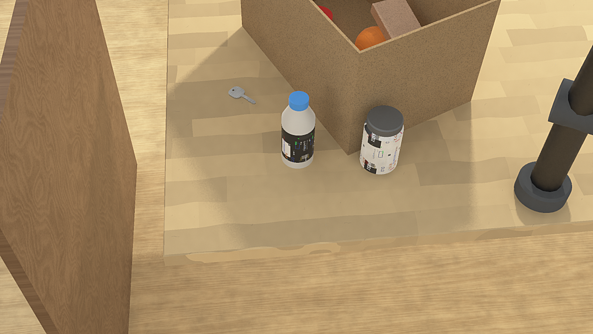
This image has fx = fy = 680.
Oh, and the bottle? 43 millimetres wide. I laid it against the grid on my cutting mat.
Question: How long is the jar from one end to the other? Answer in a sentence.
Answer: The overall length of the jar works out to 95 millimetres.

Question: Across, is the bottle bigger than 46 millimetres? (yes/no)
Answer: No.

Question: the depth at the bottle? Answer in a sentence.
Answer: The distance from the camera to the bottle is 872 millimetres.

